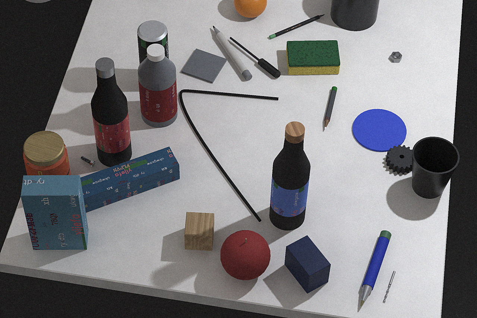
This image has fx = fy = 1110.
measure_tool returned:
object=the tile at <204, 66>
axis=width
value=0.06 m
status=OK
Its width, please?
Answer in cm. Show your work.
True size = 6.0 cm, as given
No estimate is needed, so the answer is 6.0 cm.
